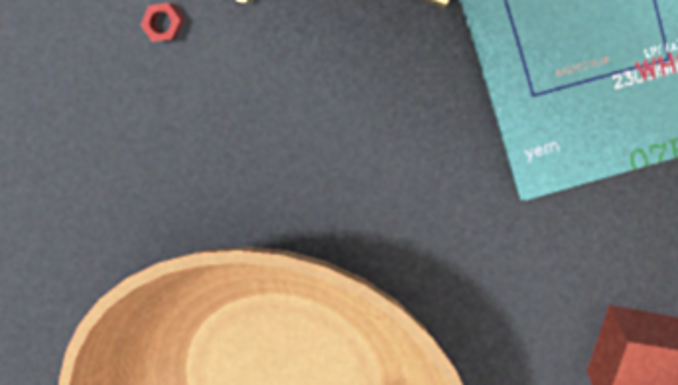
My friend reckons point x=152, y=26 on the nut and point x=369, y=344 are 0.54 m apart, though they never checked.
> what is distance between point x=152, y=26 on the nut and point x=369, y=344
0.11 m.
